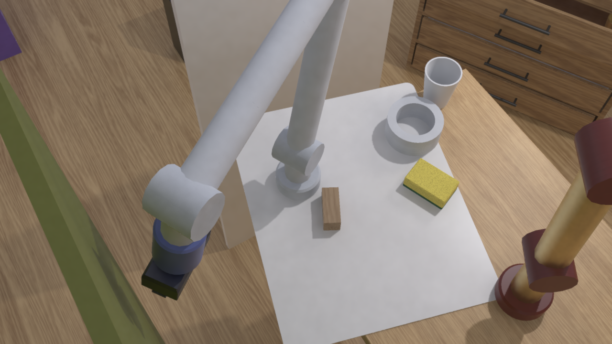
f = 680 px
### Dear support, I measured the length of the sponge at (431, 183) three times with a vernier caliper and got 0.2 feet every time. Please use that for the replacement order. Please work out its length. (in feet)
0.2 feet.

